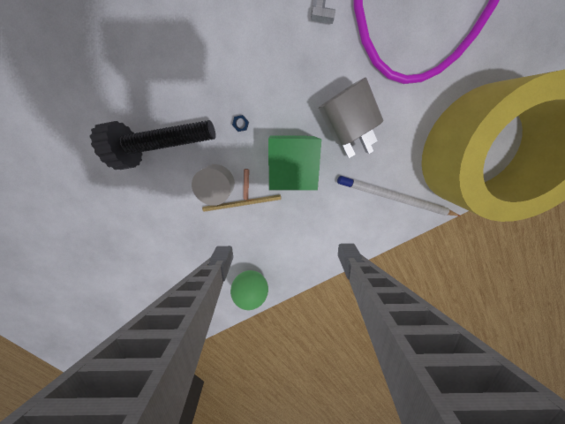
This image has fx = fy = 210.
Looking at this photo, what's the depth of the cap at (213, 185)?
194 millimetres.
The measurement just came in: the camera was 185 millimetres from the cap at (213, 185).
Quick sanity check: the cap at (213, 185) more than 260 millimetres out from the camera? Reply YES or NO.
NO.
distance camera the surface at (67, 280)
247 millimetres.
